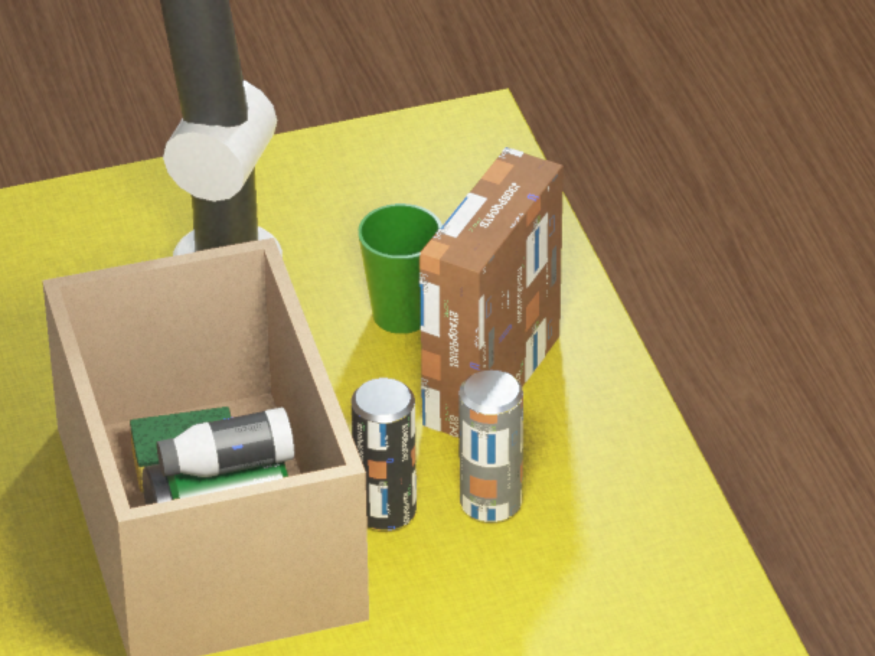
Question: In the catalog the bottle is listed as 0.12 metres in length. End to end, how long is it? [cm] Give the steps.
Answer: Physical size ~ 12.0 cm (your figure)
Answer: 12.0 cm
